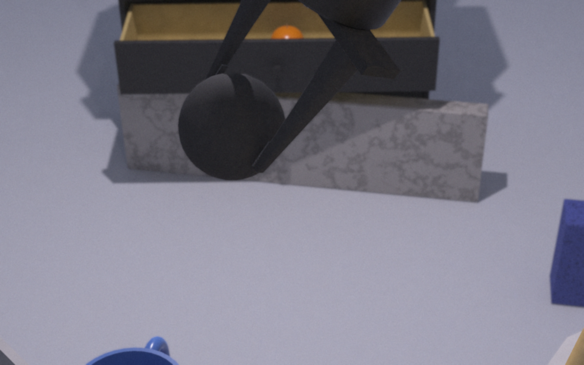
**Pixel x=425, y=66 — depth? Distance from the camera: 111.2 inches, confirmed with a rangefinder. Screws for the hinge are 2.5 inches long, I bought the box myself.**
111.2 inches

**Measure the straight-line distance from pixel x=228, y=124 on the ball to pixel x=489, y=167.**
106.9 inches

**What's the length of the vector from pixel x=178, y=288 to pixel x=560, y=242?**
42.4 inches

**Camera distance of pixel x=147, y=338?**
103 inches

